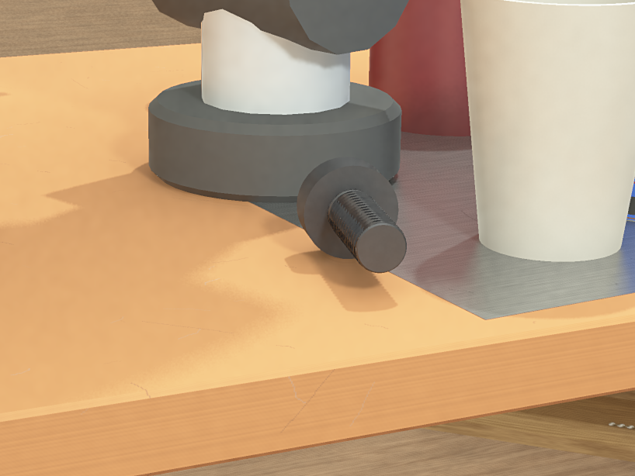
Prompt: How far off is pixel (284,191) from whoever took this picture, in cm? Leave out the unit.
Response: 79.3

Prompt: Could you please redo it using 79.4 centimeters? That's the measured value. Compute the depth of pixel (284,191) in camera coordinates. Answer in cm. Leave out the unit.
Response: 79.4

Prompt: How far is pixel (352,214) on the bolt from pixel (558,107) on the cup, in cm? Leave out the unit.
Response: 8.9

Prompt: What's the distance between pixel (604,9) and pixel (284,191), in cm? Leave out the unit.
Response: 17.7

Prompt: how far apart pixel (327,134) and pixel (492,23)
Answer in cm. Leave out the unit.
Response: 11.9

